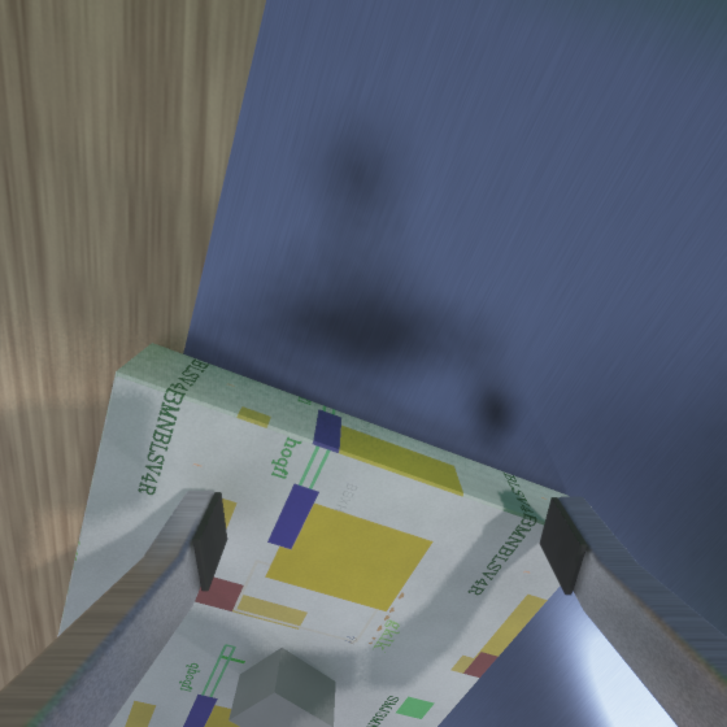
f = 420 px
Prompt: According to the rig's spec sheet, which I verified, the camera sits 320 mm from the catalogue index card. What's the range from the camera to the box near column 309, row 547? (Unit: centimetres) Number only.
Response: 13.4

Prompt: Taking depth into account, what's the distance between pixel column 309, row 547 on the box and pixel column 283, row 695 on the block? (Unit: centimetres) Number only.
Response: 5.5

